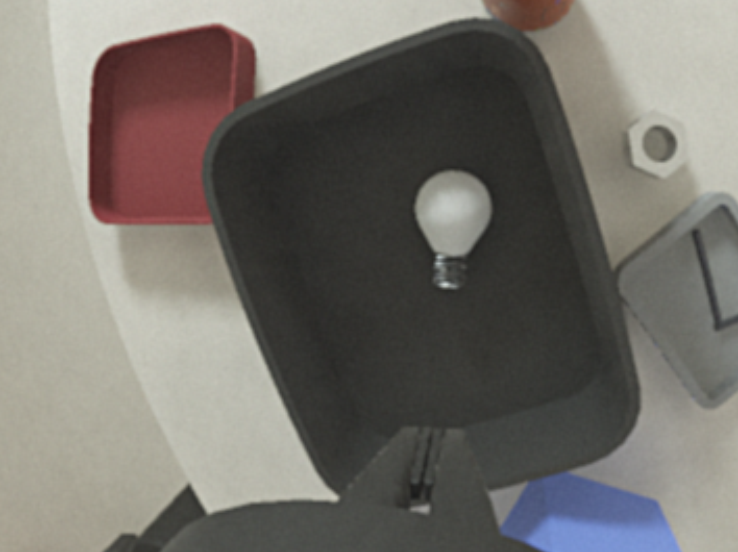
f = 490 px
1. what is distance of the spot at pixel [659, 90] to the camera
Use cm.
22.1
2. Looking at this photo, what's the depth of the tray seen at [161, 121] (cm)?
29.5
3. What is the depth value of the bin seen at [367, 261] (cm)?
27.8
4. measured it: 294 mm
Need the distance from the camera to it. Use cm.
29.4
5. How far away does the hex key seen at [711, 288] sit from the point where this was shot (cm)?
24
